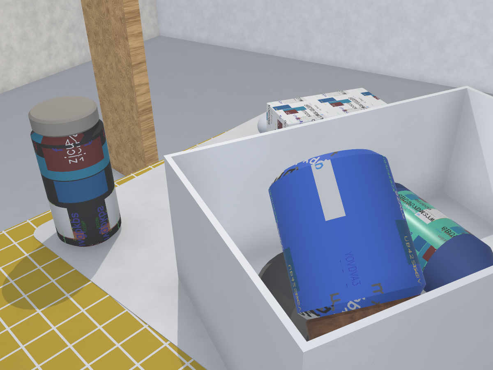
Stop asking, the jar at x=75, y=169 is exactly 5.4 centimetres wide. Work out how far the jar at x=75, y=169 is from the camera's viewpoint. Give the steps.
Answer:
Real size ≈ 5.4 cm (given)
Edge pixels: (42, 178), (110, 164)
Size in the image = √((110 - 42)² + (178 - 164)²) = 69 px
Focal length ≈ 500 px
Depth = focal length × real size / size in the image = 500 × 5.4 / 69 = 39.1 cm
